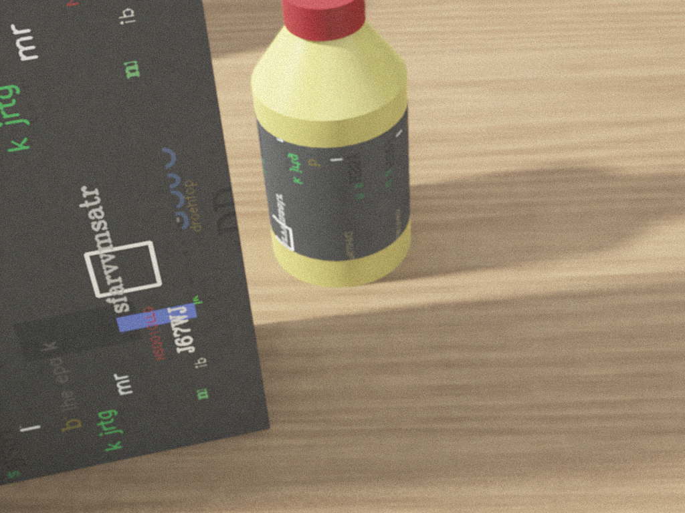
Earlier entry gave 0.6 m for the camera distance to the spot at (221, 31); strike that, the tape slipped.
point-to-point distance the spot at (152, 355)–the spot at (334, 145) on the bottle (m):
0.104
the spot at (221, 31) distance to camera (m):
0.614
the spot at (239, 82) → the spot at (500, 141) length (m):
0.141
